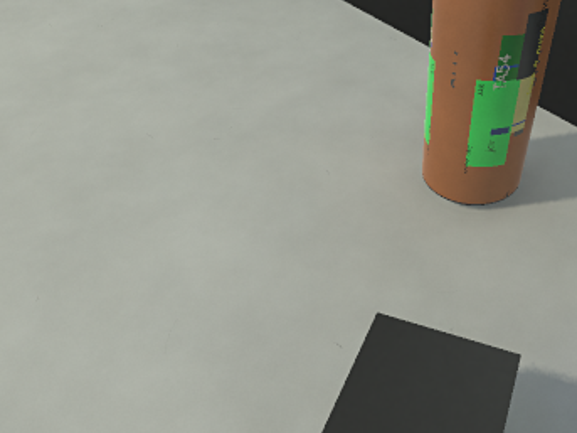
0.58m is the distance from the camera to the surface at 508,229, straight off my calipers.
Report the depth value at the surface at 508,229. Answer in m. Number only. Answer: 0.58
